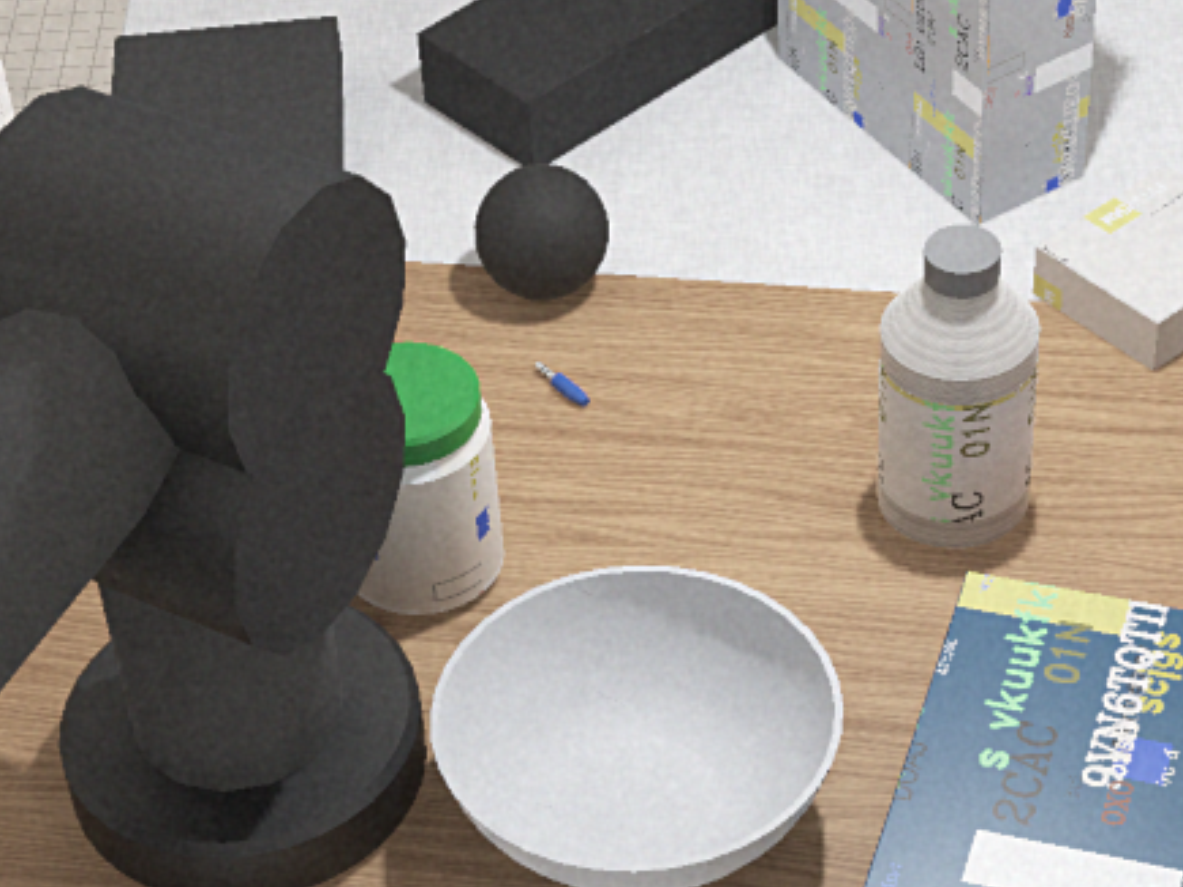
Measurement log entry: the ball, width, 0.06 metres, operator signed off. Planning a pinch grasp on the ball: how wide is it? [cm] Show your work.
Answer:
Physical size = 6.0 cm (your figure)
No estimate is needed, so the answer is 6.0 cm.
